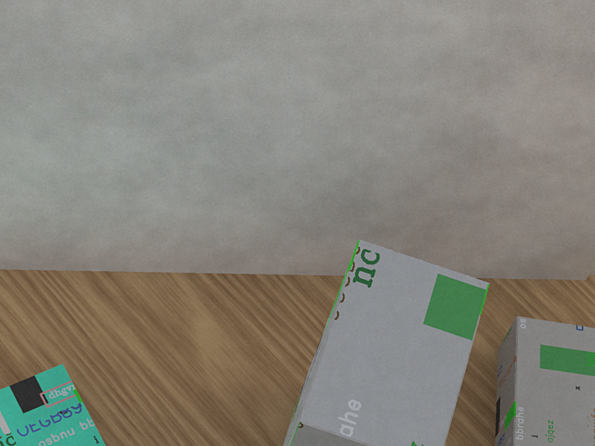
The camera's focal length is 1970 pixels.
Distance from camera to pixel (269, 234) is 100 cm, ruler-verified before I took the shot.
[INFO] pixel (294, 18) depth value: 83.8 cm
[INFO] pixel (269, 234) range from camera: 100 cm
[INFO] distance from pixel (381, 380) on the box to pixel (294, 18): 15.8 cm
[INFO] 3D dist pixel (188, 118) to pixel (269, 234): 11.8 cm
